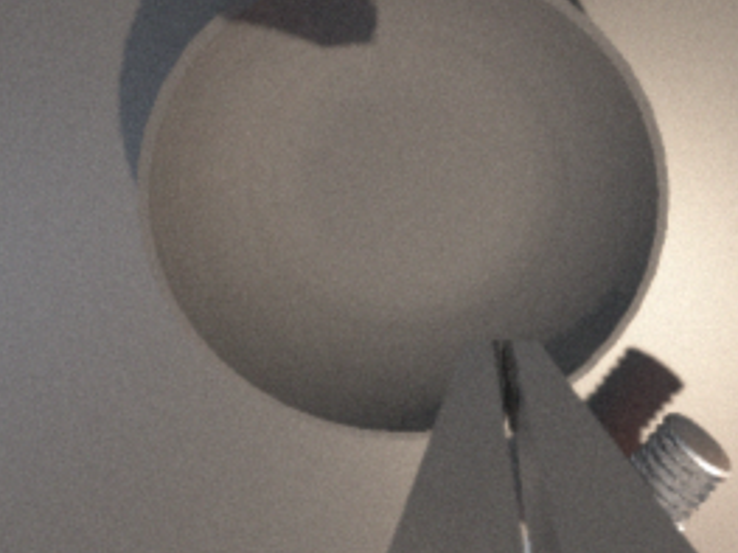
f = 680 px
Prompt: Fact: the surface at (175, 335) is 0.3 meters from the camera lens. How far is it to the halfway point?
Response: That comes to 0.15 meters.

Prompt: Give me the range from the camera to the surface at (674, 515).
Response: 0.268 meters.

